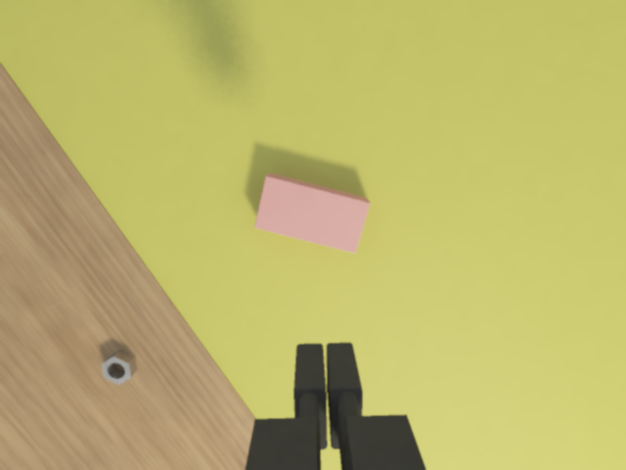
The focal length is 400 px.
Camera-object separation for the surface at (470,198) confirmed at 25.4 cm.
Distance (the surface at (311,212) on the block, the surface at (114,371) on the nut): 18.5 cm
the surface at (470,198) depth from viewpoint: 25.4 cm
